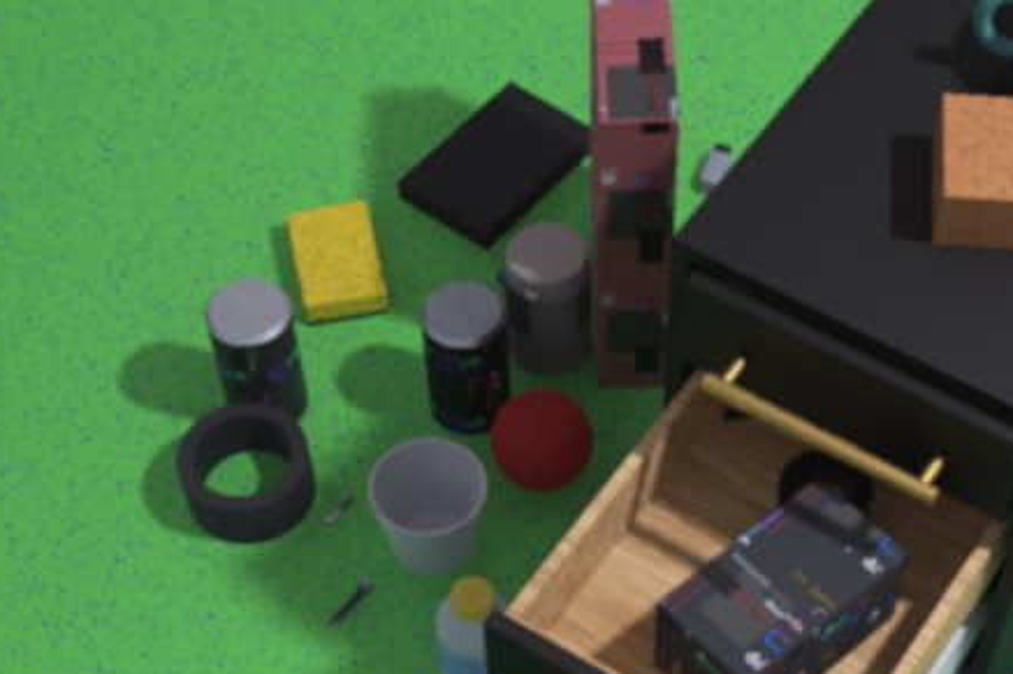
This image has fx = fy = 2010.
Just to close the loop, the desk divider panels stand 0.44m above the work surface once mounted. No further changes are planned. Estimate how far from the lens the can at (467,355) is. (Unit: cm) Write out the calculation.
Actual size ≈ 6.4 cm
Edges: (425, 360), (508, 355)
Size in the image = √((508 − 425)² + (360 − 355)²) = 83 px
Depth = focal length × actual size ÷ size in the image = 2010 × 6.4 ÷ 83 = 155.0 cm
